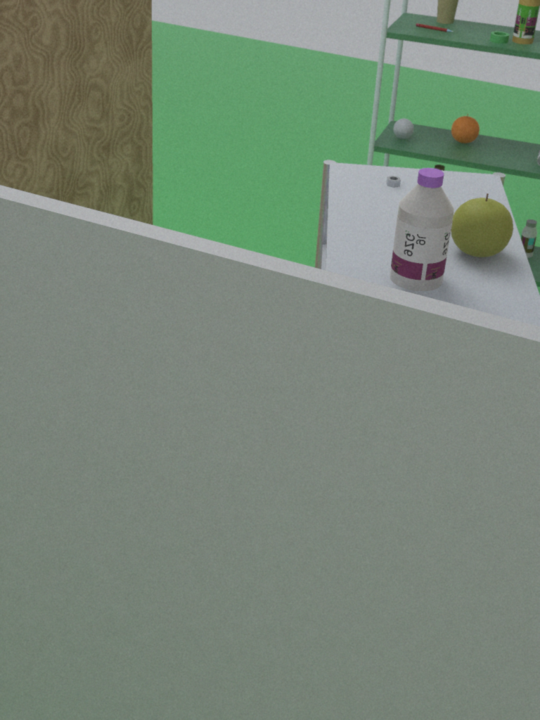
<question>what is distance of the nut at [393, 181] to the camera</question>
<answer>The depth at the nut at [393, 181] is 154.2 centimetres.</answer>
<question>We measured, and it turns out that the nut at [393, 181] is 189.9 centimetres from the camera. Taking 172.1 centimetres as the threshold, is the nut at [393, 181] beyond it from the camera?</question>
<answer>Yes.</answer>
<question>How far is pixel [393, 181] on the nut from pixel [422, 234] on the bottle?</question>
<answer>Pixel [393, 181] on the nut and pixel [422, 234] on the bottle are 41 centimetres apart.</answer>
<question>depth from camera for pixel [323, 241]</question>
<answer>The camera sees pixel [323, 241] at a depth of 207 centimetres.</answer>
